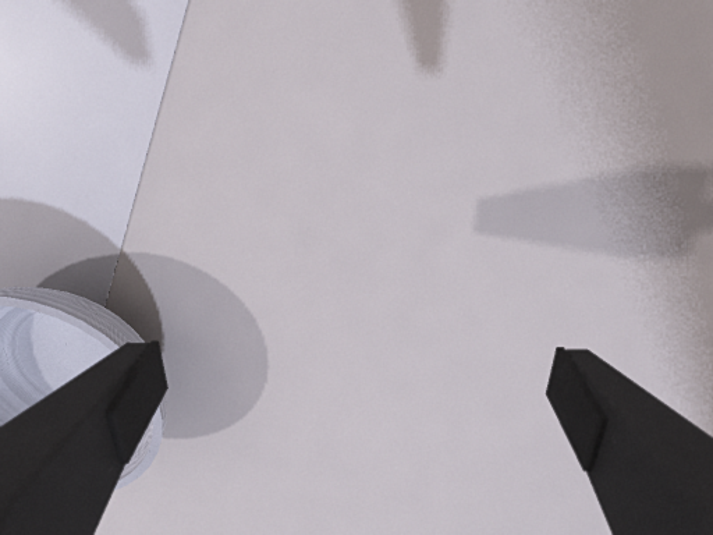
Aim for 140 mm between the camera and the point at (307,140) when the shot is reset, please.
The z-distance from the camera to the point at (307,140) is 147 mm.
